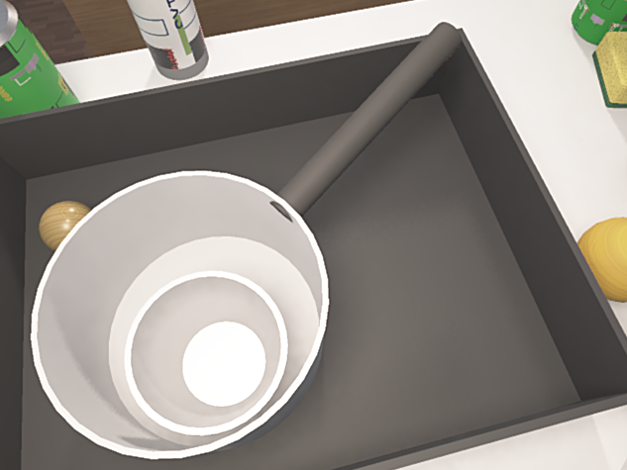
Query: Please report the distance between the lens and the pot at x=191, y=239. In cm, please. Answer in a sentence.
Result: It's about 38.1 cm away.
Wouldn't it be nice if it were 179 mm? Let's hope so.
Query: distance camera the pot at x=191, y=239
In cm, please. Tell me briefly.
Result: 38.1 cm, roughly.
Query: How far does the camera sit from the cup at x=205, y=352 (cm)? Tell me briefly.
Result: Roughly 33 cm from the viewpoint.
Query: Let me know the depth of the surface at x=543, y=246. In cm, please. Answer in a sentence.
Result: It's about 33.3 cm away.
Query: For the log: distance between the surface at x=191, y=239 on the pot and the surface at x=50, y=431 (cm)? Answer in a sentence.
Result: They're about 16.8 cm apart.
